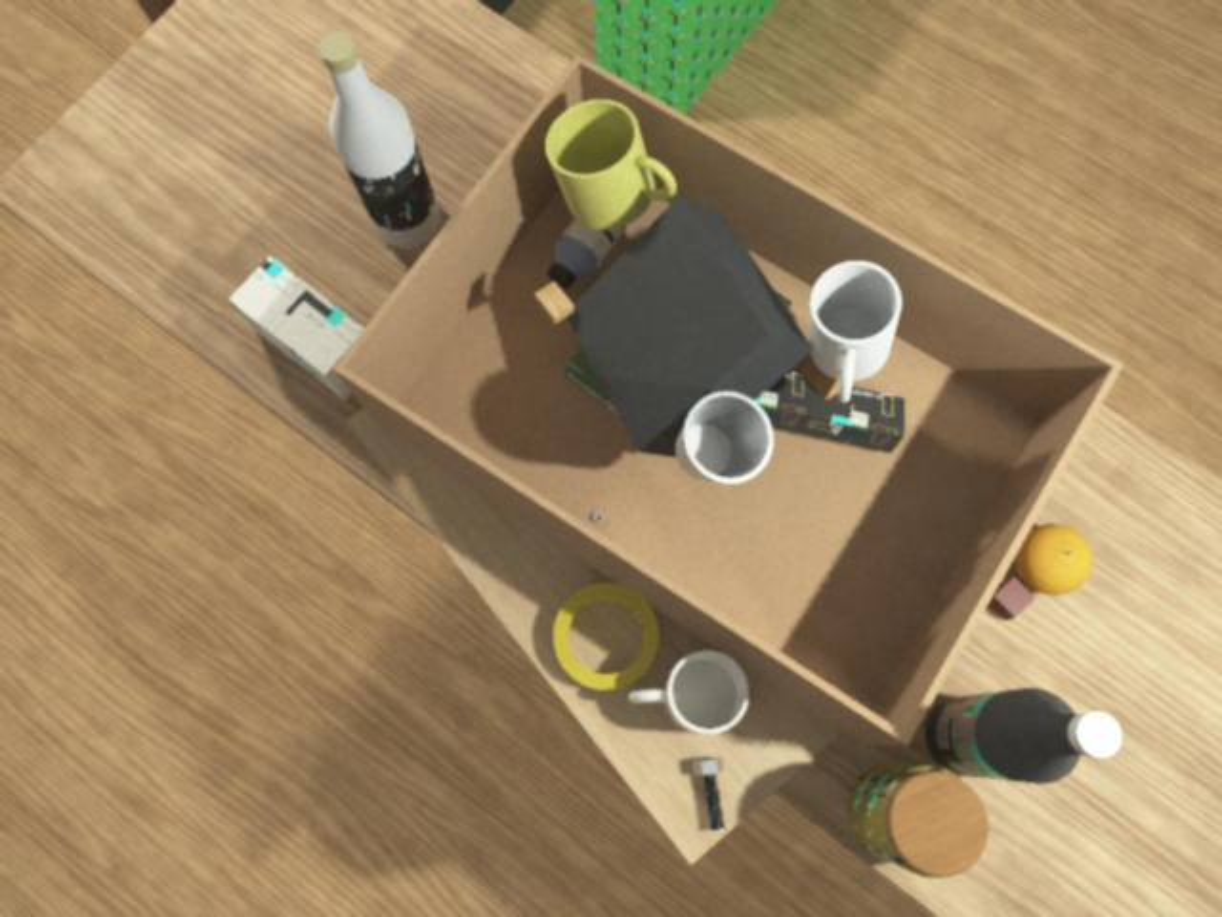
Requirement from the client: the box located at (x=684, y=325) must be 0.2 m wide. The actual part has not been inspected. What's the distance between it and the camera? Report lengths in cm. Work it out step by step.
Real size ~ 18.1 cm
Endpoints: (602, 380), (757, 268)
Size in the image = sqrt((757 - 602)**2 + (380 - 268)**2) = 191 px
Focal length ~ 1030 px
Depth = focal length * real size / size in the image = 1030 * 18.1 / 191 = 97.6 cm
